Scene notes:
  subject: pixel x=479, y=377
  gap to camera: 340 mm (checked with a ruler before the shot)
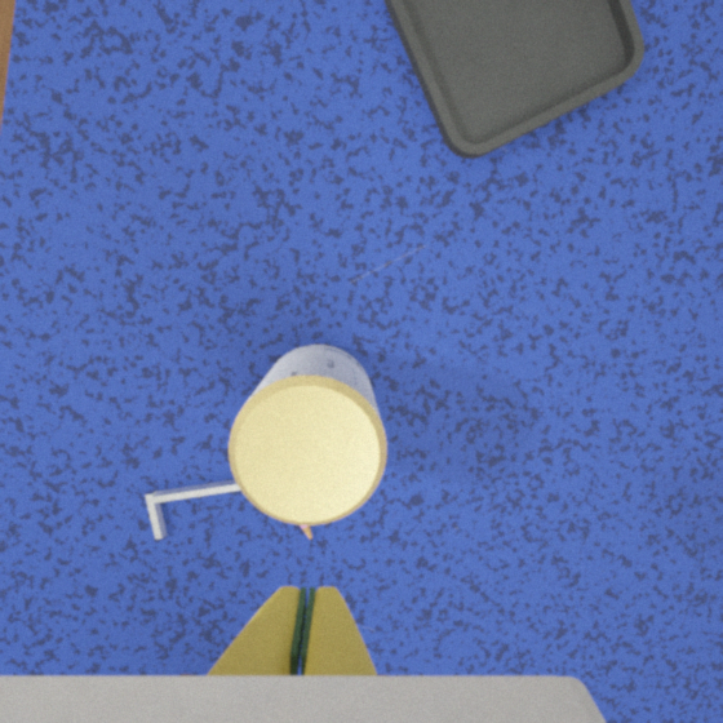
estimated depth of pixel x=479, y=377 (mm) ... 340
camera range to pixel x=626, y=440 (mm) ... 354
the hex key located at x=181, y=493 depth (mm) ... 336
